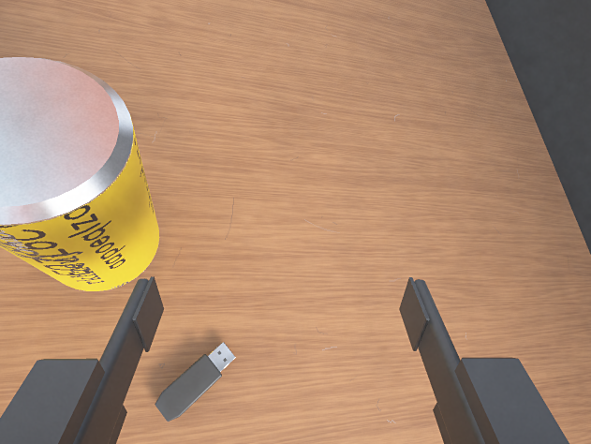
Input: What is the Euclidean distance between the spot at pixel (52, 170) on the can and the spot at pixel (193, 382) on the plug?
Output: Approx. 140 millimetres.
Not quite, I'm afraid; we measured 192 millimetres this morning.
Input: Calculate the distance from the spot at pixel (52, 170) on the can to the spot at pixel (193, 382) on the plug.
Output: 192 millimetres.
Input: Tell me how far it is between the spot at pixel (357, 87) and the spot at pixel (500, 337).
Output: Approx. 349 millimetres.
